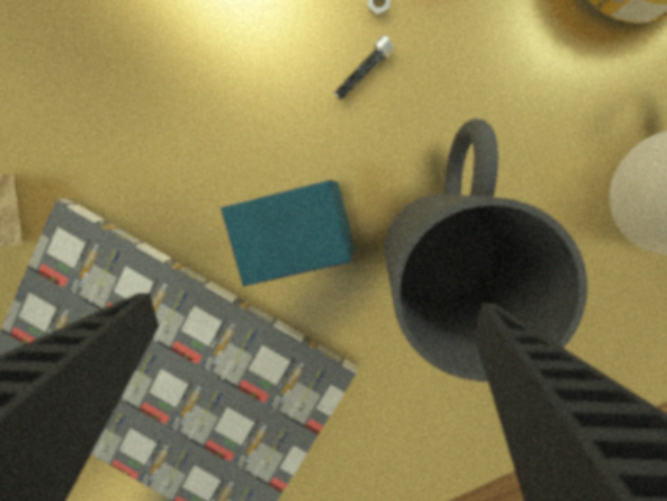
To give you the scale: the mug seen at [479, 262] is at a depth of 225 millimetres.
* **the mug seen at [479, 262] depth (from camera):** 225 millimetres.
